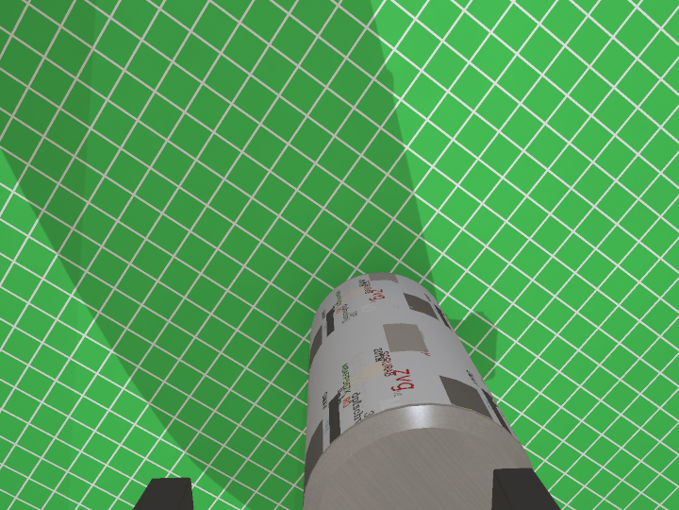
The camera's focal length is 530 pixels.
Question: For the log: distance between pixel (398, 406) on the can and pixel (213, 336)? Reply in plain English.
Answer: Approximately 0.142 m.

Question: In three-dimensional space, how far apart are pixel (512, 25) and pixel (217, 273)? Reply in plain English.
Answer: I'd say 0.17 m.

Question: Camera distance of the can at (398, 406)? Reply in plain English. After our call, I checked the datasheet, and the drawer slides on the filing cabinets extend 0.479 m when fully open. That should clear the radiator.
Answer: Depth: 0.14 m.

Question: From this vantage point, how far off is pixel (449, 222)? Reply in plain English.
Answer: Looks like 0.247 m.

